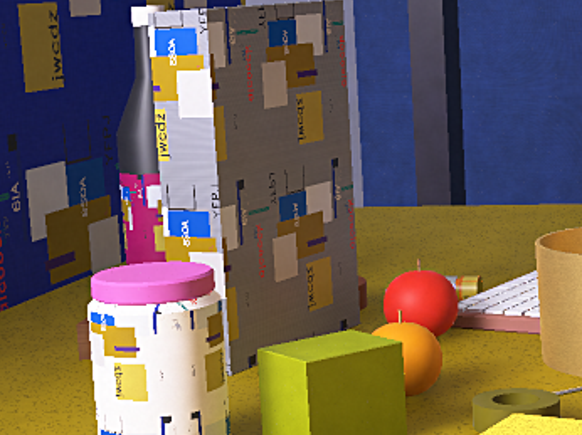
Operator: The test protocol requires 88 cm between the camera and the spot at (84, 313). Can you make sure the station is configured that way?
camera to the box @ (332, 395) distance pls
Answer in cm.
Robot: 100
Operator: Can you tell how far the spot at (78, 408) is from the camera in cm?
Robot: 117
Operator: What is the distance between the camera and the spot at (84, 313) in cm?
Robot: 155
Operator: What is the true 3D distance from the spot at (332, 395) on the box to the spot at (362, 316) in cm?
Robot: 46
